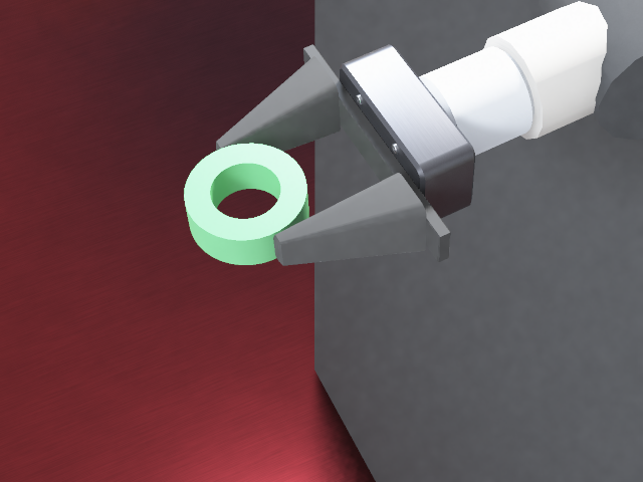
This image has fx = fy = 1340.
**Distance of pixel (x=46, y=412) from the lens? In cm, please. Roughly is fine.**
180 cm

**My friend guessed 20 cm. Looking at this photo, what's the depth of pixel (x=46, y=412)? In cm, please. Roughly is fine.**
180 cm

